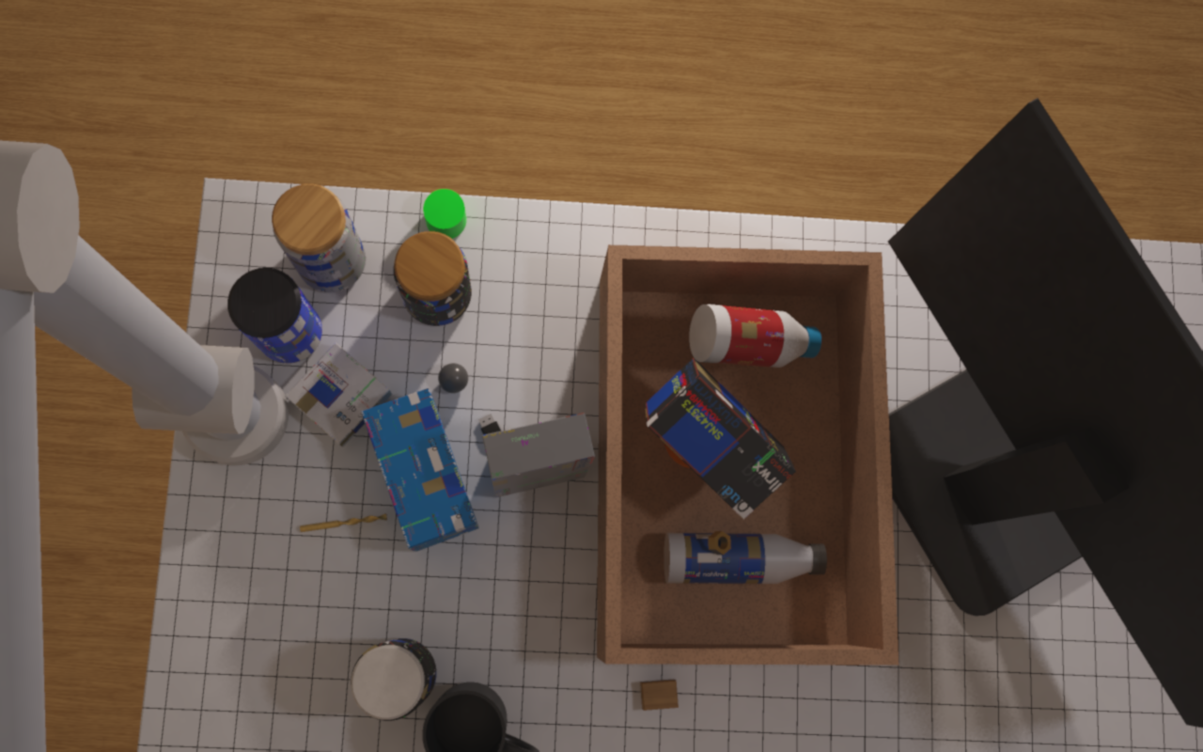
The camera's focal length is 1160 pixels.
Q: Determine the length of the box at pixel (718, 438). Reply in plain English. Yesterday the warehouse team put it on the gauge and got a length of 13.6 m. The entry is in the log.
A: About 13.6 cm, going by the photo. Is 13.6 m a typo?
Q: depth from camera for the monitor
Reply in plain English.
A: It's about 94.2 cm away.
